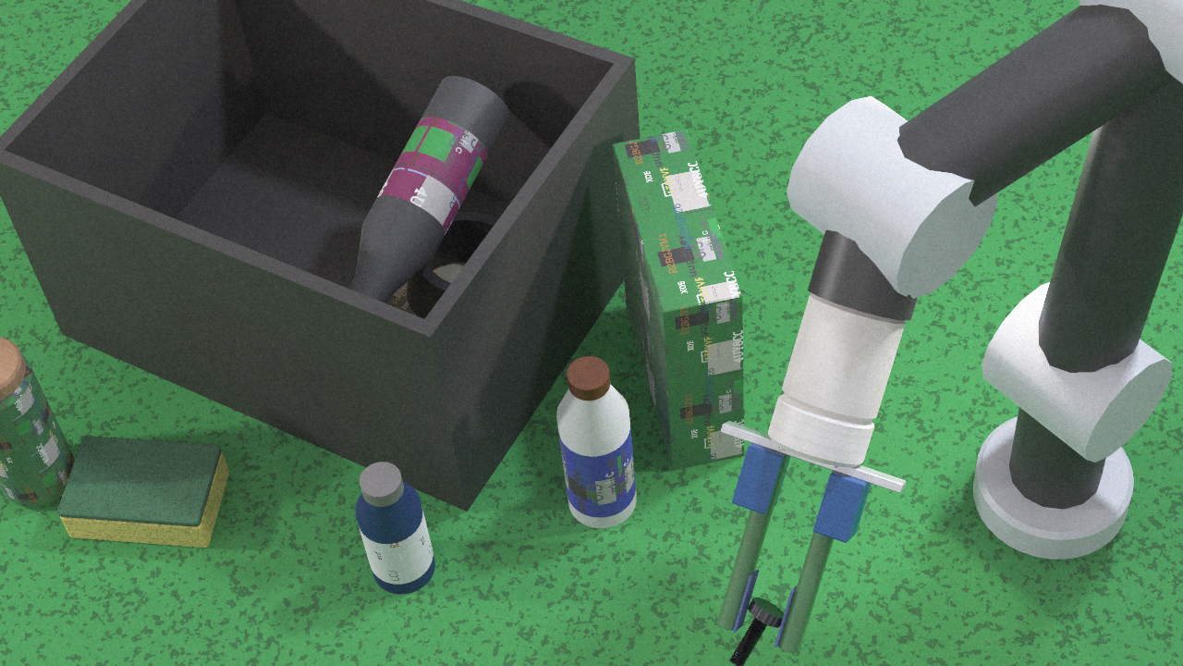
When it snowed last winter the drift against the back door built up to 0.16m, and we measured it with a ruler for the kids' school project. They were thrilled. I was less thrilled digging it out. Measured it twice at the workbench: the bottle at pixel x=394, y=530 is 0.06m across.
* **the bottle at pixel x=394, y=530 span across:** 0.06m
